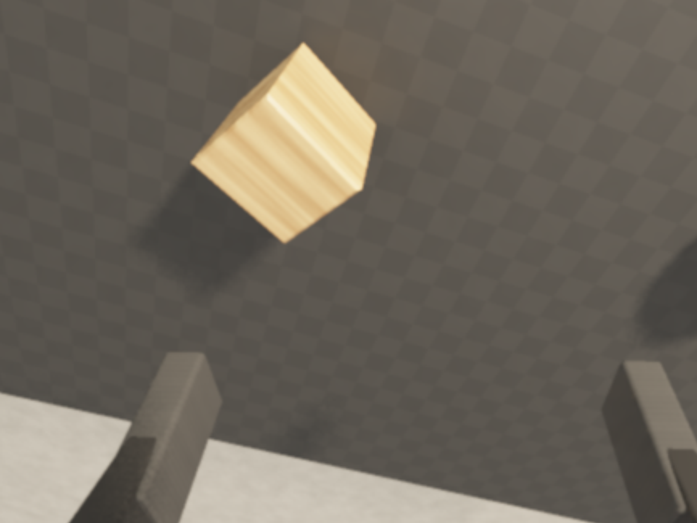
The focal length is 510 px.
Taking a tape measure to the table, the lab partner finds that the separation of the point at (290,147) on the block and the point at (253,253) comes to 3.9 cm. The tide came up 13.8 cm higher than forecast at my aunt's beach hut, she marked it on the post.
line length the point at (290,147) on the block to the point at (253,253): 3.9 cm
